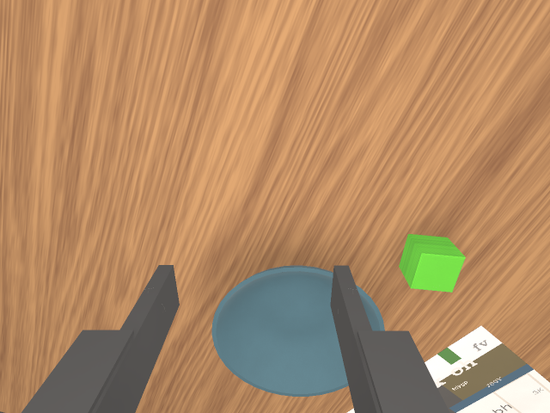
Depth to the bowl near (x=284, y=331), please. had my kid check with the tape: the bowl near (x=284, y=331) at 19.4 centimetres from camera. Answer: 19.4 centimetres
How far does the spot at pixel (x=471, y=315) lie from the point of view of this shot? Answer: 18.5 centimetres
